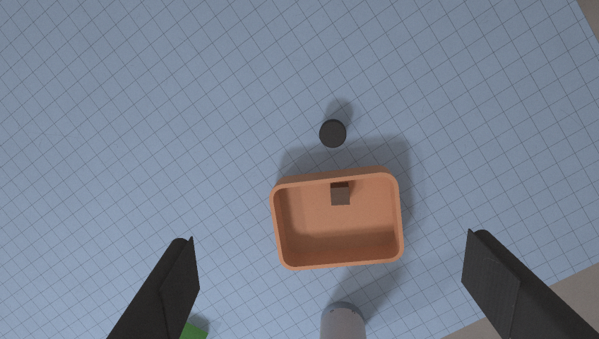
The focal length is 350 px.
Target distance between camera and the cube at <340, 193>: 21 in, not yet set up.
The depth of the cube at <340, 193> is 16.4 in.
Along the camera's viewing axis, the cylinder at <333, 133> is 15.8 in out.
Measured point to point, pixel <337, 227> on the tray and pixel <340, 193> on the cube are 2.2 in apart.
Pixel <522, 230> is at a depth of 16.9 in.
